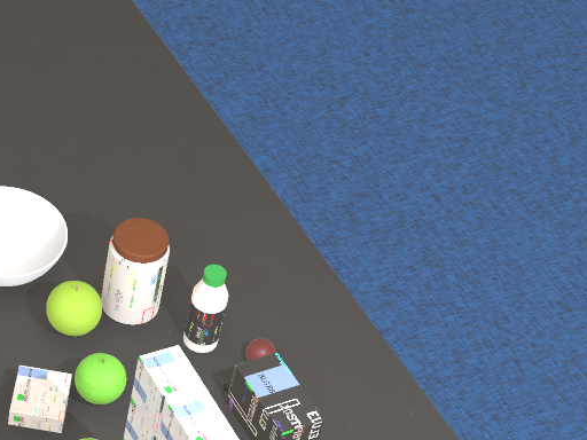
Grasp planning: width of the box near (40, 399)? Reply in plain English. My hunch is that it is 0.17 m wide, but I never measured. I'd put it at 0.07 m.
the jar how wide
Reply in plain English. Something like 0.08 m.
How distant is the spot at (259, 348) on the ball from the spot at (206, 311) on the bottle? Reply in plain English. approx 0.09 m
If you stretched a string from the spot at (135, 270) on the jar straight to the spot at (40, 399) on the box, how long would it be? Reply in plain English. Just about 0.22 m.
